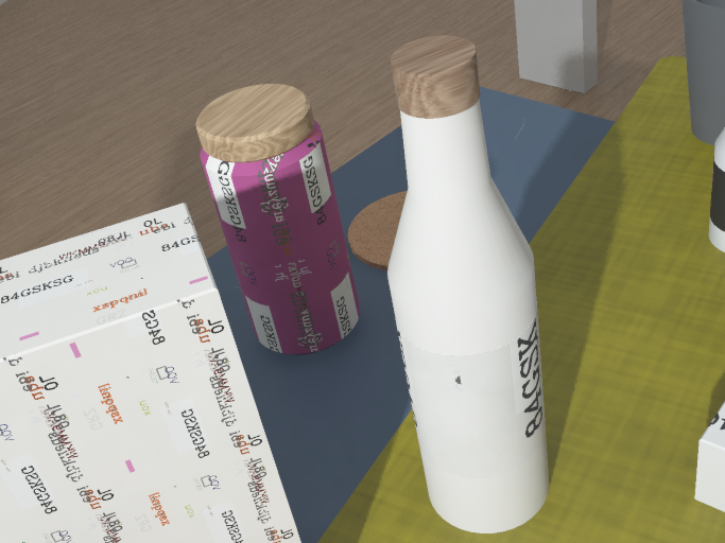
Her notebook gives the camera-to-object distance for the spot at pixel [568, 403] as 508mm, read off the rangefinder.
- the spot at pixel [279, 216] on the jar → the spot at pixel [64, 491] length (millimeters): 211
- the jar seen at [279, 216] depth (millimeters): 509
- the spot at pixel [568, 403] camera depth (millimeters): 508
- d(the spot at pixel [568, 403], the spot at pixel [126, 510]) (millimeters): 251
